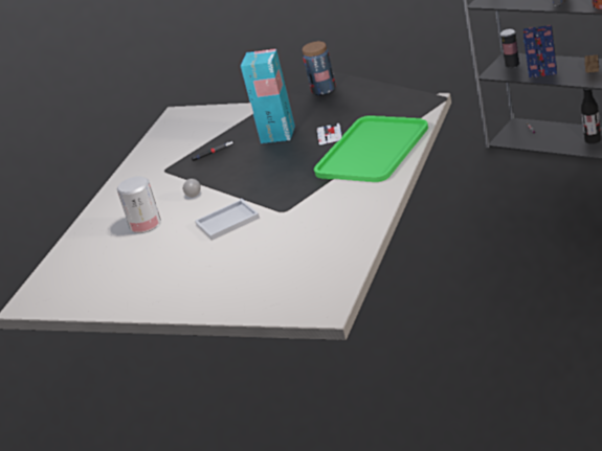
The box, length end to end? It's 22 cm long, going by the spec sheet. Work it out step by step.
True size = 22.0 cm, as given
No estimate is needed, so the answer is 22.0 cm.
